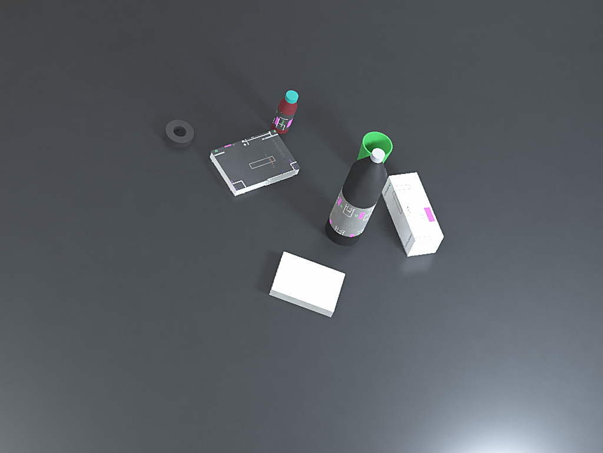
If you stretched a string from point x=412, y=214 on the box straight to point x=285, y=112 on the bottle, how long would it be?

0.4 meters

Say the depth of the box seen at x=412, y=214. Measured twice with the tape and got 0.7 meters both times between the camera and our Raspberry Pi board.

5.14 meters

